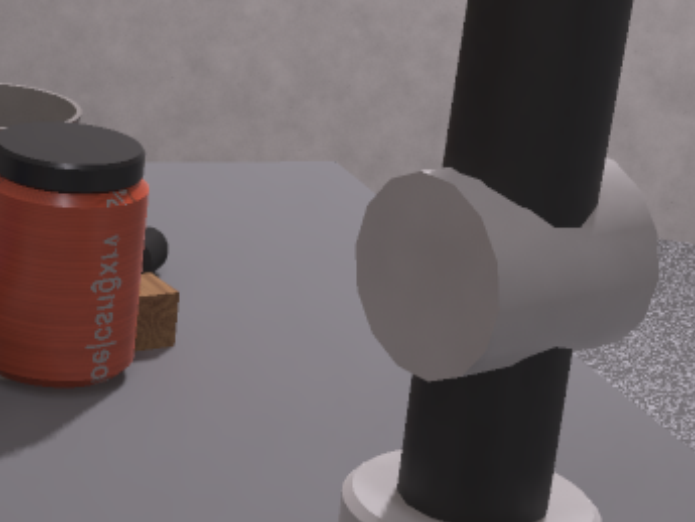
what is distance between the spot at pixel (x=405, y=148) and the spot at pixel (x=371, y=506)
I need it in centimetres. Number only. 329.5
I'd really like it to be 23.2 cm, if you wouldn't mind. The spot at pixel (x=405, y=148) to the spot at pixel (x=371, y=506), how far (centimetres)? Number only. 329.5
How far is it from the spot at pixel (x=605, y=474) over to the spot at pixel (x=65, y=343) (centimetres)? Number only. 26.8
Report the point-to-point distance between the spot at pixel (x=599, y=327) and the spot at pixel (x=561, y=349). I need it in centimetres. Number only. 1.8
